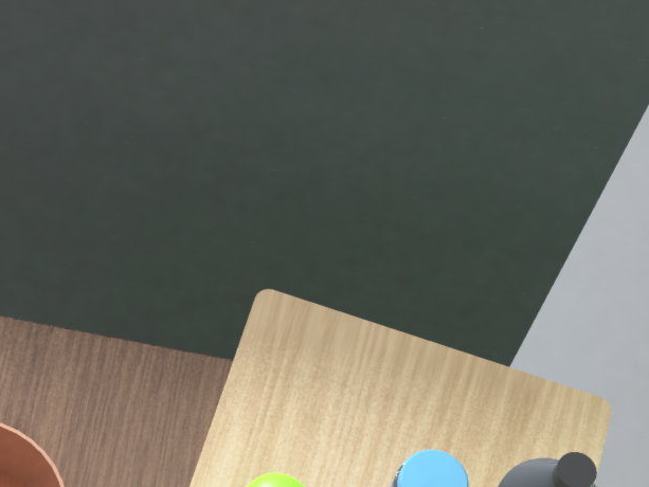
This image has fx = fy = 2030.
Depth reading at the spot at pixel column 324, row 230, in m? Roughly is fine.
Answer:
About 2.3 m
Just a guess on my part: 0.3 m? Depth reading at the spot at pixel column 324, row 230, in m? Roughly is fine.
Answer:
About 2.3 m
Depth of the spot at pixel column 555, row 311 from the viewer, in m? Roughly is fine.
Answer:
About 3 m
